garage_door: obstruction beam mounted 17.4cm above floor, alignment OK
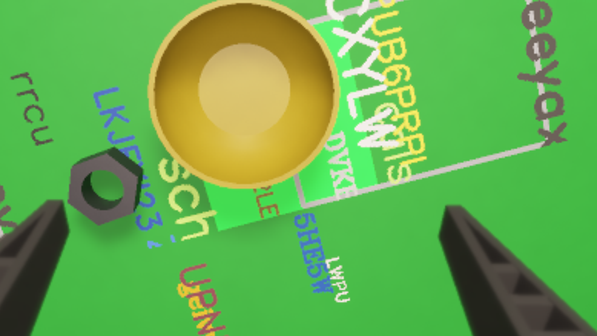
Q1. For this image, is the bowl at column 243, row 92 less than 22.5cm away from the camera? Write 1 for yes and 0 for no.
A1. 0

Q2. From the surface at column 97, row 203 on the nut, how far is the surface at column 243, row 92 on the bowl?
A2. 11cm

